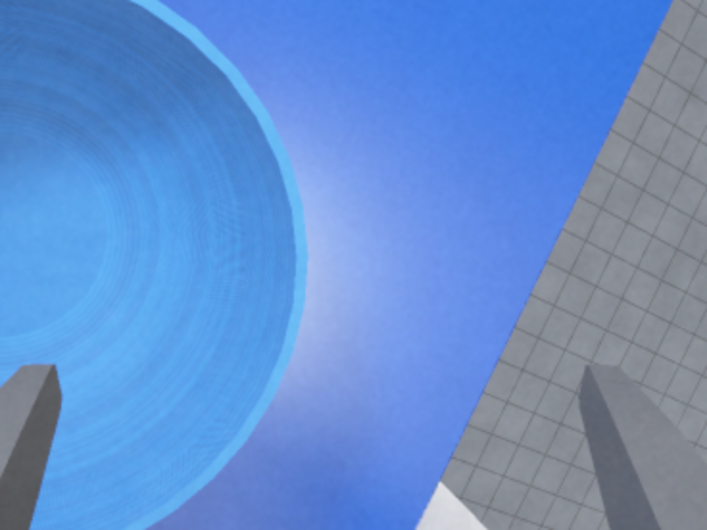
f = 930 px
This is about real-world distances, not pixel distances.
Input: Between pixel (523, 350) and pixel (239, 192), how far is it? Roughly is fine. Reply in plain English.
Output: The segment joining pixel (239, 192) and pixel (523, 350) has a length of 92 cm.
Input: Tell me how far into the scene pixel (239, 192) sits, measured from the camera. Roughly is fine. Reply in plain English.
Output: The z-distance from the camera to pixel (239, 192) is 25 cm.
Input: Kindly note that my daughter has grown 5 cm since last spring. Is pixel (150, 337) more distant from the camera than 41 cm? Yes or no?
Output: No.
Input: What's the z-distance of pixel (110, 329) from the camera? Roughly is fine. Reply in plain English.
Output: Along the camera's viewing axis, pixel (110, 329) is 27 cm out.
